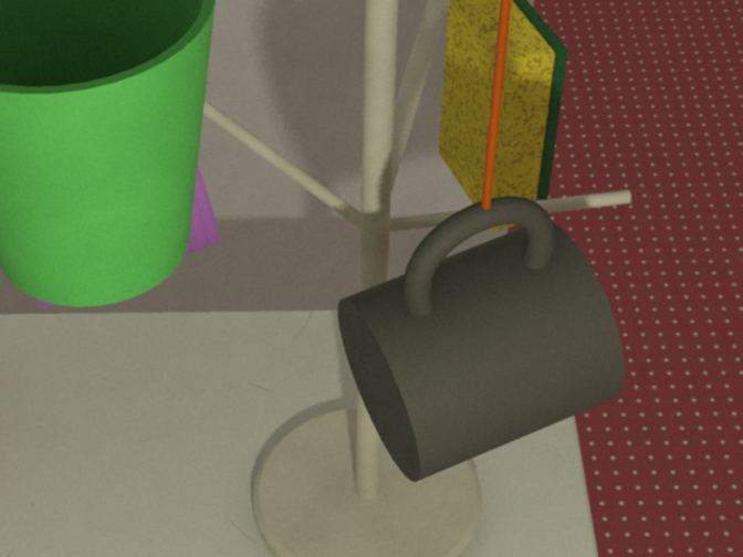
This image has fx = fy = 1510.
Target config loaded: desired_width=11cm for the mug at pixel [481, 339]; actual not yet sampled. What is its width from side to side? Approximately 10cm.
